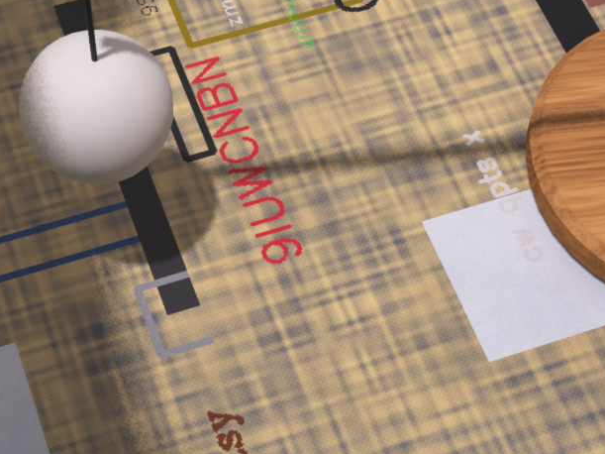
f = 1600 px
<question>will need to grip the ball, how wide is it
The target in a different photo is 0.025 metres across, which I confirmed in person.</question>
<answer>~0.039 metres</answer>
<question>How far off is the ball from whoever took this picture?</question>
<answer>~0.392 metres</answer>
